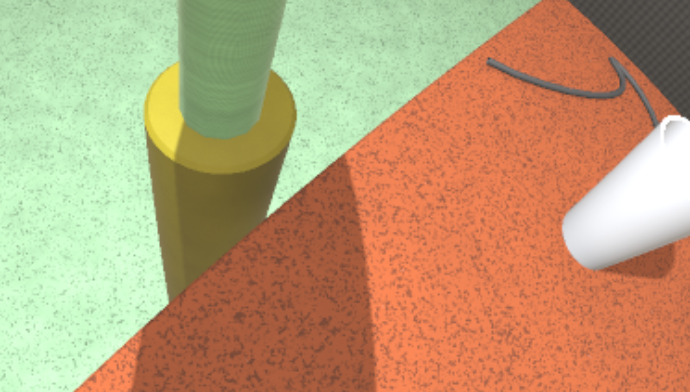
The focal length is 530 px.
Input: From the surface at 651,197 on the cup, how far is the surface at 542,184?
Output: 10.5 centimeters or so.
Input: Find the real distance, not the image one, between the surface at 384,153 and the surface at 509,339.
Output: 13.9 centimeters
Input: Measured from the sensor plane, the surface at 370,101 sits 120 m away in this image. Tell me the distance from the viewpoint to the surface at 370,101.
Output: It looks closer to 120.8 centimeters, so I'd double-check that 120 m.
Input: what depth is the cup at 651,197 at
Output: Its depth is about 26.6 centimeters.
